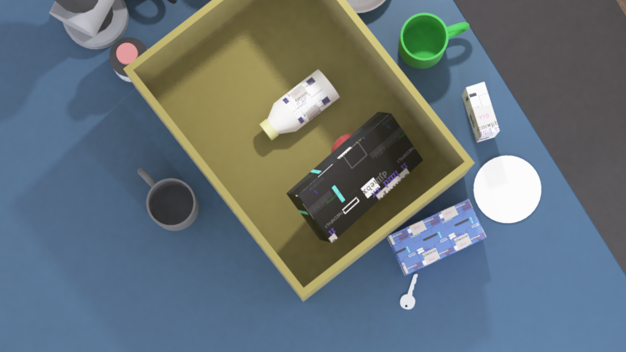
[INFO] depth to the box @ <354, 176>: 3.1 m
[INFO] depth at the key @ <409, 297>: 3.2 m
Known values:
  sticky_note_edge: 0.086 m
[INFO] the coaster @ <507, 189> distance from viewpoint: 3.2 m
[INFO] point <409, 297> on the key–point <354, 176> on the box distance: 0.2 m
